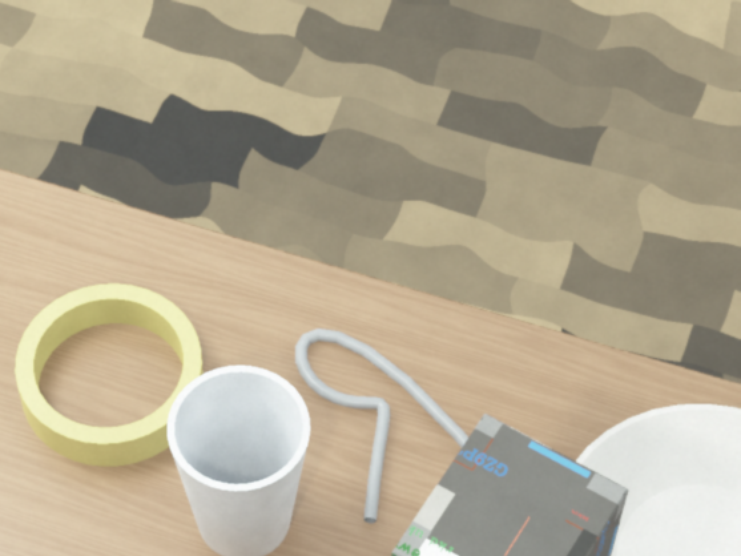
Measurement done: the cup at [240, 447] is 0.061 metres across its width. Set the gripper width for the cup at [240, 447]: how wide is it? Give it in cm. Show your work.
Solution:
Actual span ≈ 6.1 cm (as stated)
There's nothing to calculate: the width is 6.1 cm.
